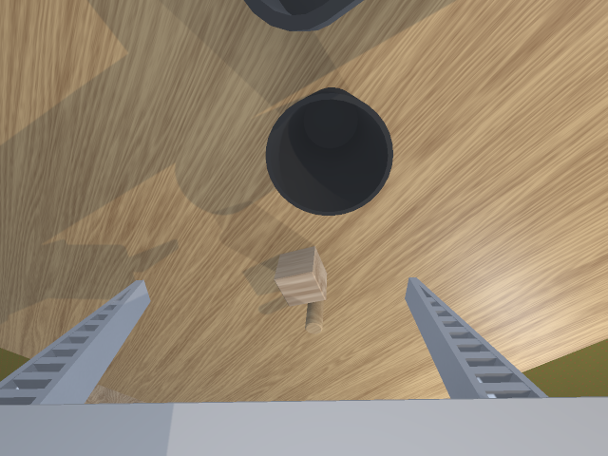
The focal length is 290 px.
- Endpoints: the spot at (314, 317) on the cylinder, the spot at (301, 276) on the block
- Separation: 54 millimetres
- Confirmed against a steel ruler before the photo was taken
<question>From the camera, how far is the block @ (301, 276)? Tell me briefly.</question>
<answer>299 millimetres.</answer>
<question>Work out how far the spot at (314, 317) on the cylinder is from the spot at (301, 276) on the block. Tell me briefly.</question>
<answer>54 millimetres</answer>
